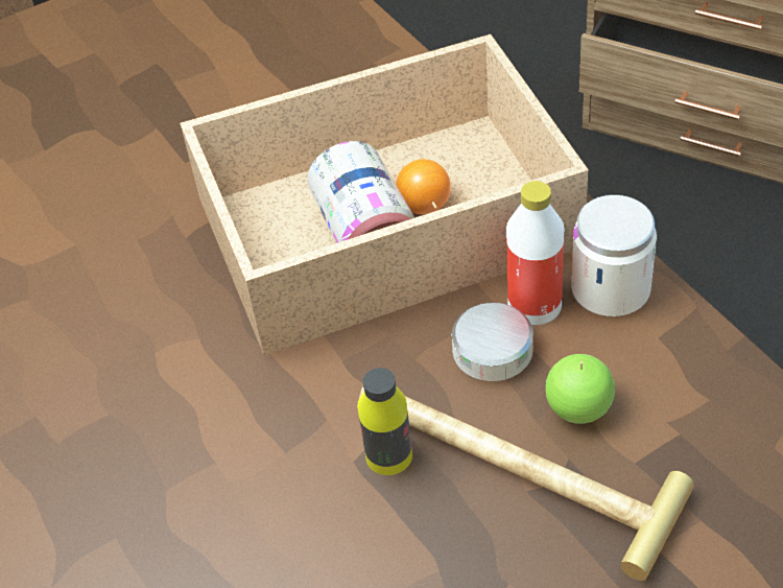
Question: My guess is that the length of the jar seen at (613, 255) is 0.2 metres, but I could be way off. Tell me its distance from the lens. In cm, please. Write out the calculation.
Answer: Physical size ≈ 12.9 cm
Edge pixels: (611, 316), (616, 196)
Size in the image = √((616 − 611)² + (316 − 196)²) = 120 px
Focal length ≈ 1290 px
Distance from the camera = focal length × physical size ÷ size in the image = 1290 × 12.9 ÷ 120 = 138.7 cm
